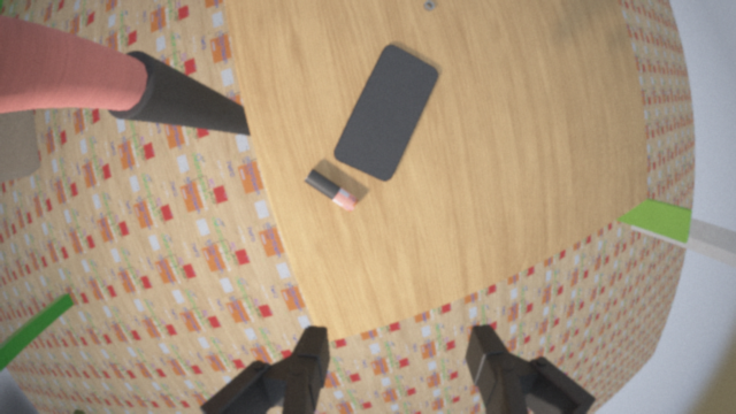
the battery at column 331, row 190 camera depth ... 32 centimeters
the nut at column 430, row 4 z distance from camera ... 30 centimeters
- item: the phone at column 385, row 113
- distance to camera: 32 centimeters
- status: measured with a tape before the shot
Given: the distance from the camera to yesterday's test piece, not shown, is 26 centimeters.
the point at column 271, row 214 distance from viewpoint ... 119 centimeters
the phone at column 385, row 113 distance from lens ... 32 centimeters
